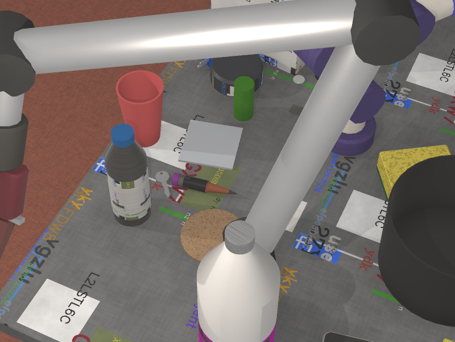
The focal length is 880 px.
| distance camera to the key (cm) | 129.5 |
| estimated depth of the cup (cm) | 126.8 |
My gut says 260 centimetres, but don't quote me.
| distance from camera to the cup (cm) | 126.8 |
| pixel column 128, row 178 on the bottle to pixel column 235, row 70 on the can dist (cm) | 32.3 |
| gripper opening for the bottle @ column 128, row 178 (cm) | 5.5 |
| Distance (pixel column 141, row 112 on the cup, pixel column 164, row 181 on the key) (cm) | 10.7 |
